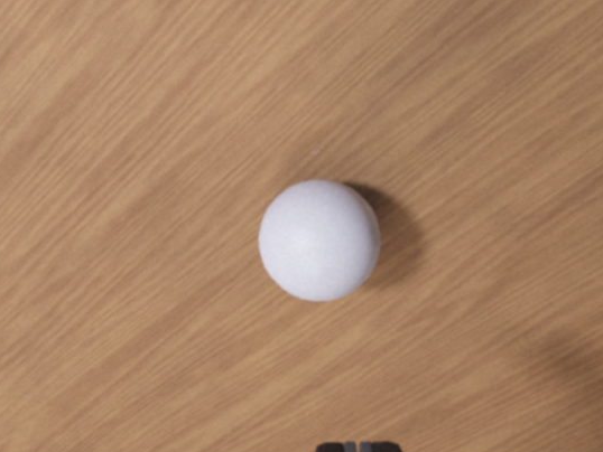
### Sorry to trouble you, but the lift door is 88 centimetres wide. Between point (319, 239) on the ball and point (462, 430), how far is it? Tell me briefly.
Looks like 14.1 centimetres.

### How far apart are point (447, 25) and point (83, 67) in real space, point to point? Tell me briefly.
Looks like 11.7 centimetres.

